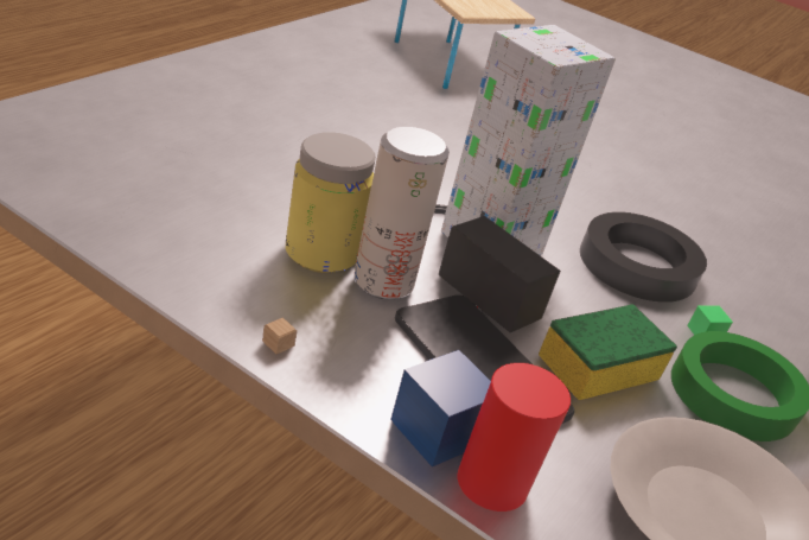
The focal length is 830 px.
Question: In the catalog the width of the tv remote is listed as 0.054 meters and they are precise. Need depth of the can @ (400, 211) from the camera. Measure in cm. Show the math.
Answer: True size ≈ 5.1 cm
Edge pixels: (367, 205), (431, 221)
Size in the image = √((431 - 367)² + (221 - 205)²) = 66 px
Depth = focal length × true size / size in the image = 830 × 5.1 / 66 = 64.1 cm
